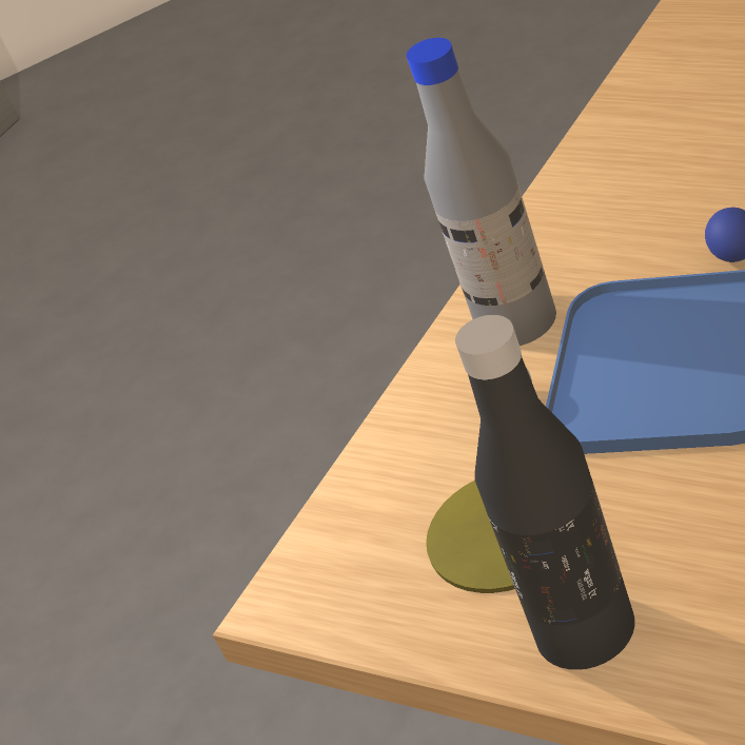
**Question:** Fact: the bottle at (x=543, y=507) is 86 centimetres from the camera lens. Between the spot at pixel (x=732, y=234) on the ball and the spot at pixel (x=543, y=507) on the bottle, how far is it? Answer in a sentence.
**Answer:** It comes to 37 centimetres.

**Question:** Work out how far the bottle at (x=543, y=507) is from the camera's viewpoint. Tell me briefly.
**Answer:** Using the given value, 86 centimetres.

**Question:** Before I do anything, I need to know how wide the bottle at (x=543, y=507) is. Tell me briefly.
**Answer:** 6 centimetres

